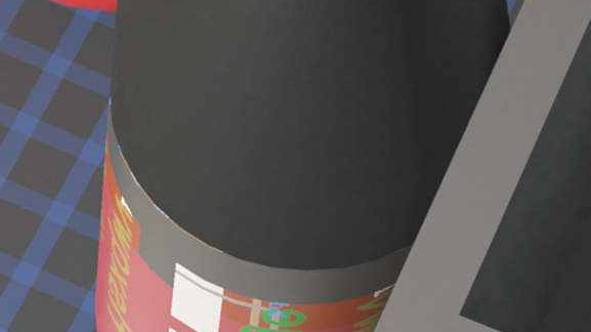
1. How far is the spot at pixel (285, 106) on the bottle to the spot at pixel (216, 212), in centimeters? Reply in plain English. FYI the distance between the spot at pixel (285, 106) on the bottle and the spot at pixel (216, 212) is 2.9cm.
It comes to 2.9cm.
